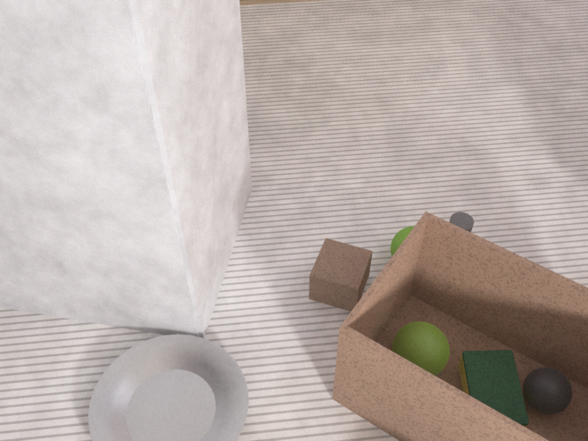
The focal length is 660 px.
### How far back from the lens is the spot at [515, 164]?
110 cm

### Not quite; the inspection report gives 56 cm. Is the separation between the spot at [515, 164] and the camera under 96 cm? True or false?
true

